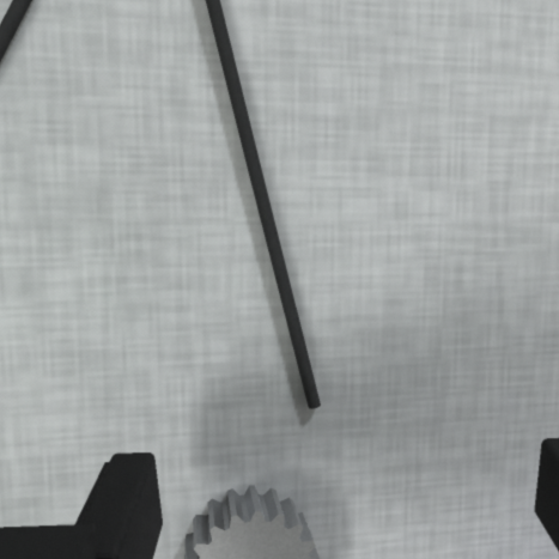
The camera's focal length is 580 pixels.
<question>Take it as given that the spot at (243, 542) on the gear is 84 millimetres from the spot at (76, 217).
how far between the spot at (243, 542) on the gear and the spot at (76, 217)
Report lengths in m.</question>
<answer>0.084</answer>
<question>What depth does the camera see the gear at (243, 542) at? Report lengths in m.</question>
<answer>0.135</answer>
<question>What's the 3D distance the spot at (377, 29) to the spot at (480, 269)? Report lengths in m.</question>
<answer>0.065</answer>
